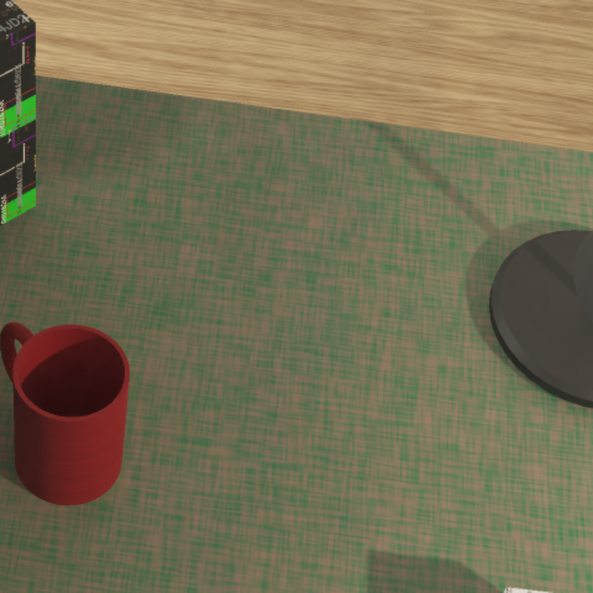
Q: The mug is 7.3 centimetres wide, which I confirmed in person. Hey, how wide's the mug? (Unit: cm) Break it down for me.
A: Physical size ≈ 7.3 cm, as given
Answer: 7.3 cm
